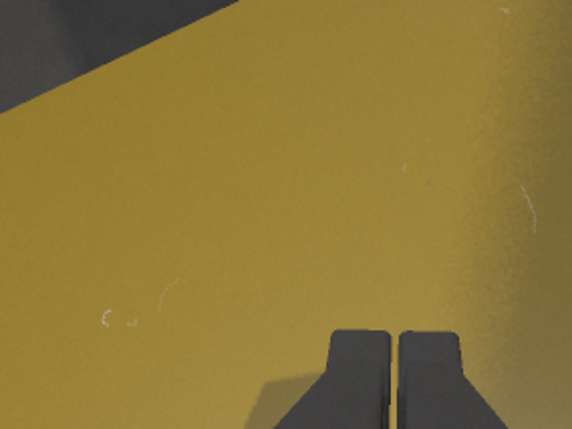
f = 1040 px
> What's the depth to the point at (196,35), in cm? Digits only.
34.2
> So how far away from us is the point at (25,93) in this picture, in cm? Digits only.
117.4
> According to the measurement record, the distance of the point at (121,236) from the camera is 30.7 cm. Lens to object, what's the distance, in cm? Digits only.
30.7
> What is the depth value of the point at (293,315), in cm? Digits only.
28.2
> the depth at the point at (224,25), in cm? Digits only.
34.2
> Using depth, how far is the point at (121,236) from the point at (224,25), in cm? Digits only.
8.1
